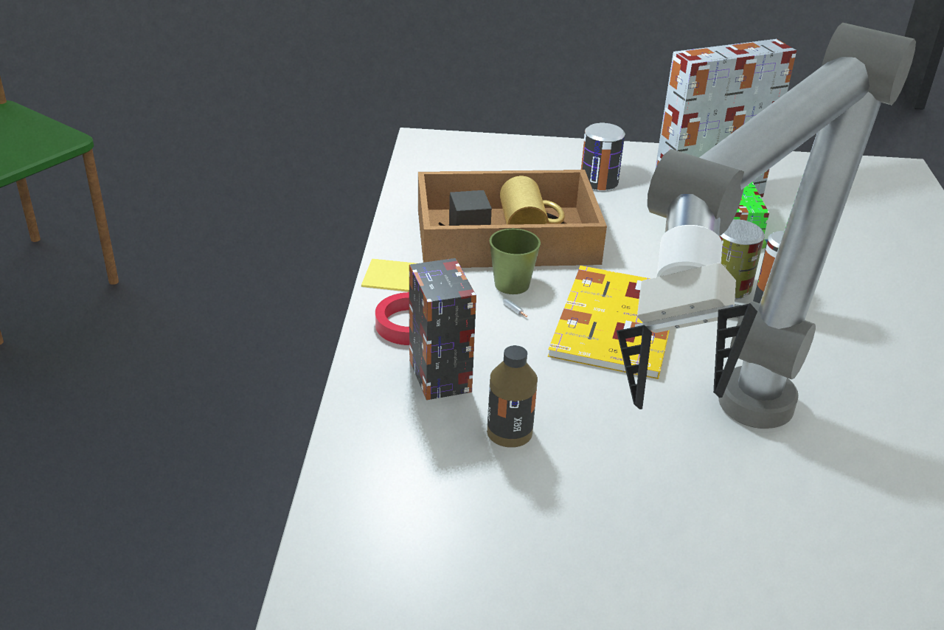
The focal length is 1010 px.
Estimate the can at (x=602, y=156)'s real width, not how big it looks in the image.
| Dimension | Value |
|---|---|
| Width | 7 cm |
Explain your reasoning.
Real span ~ 7.0 cm, as given
There's nothing to calculate: the width is 7.0 cm.
